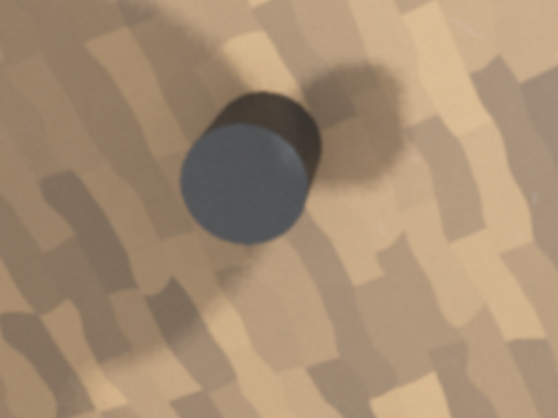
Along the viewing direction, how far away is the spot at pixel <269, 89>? ~28.4 centimeters
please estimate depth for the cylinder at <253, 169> ~25.2 centimeters
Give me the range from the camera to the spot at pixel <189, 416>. ~33.4 centimeters
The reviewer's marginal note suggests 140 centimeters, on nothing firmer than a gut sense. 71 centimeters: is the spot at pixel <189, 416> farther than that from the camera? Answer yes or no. No
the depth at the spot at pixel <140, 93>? ~29.1 centimeters
